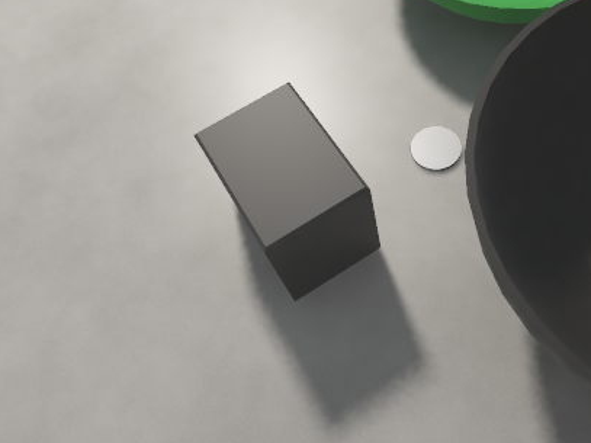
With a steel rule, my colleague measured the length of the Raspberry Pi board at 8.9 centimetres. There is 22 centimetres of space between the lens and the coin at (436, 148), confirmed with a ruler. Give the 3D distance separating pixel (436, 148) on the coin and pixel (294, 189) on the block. 7.1 centimetres
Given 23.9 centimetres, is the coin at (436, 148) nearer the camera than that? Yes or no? yes
